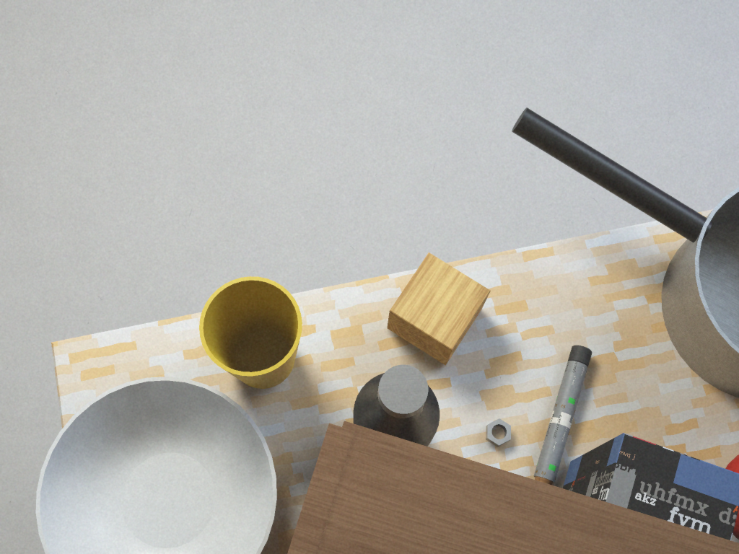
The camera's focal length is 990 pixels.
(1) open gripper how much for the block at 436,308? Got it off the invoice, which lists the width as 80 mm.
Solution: 80 mm
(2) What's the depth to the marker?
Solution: 1070 mm
